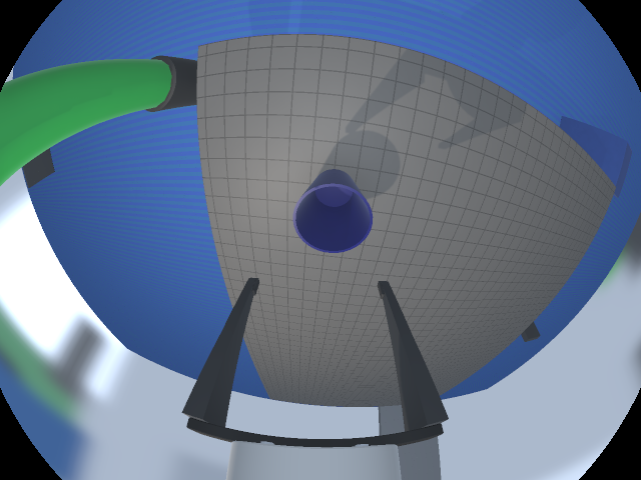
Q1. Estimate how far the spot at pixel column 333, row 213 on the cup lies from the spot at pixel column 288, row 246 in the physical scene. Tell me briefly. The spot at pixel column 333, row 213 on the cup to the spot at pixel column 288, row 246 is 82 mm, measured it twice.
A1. Using the given value, 82 mm.

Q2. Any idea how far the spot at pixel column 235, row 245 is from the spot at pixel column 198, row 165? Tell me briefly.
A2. It comes to 634 mm.

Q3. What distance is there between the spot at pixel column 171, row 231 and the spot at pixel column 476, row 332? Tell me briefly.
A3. Straight line: 1254 mm.

